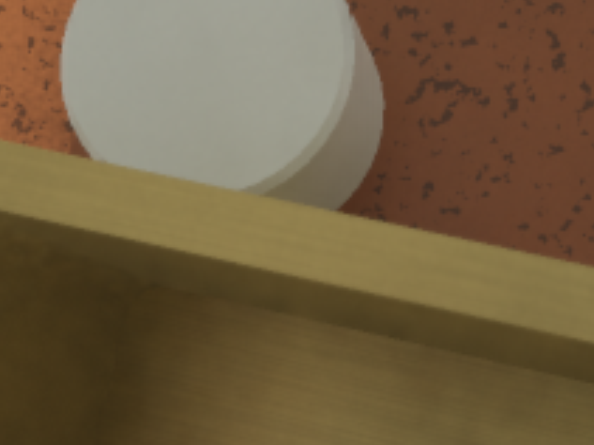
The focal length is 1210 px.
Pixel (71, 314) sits 19 cm from the camera.
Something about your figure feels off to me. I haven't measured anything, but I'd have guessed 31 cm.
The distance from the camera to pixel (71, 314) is 19 cm.
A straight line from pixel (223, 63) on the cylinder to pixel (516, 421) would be 7 cm long.
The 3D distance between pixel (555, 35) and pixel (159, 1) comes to 7 cm.
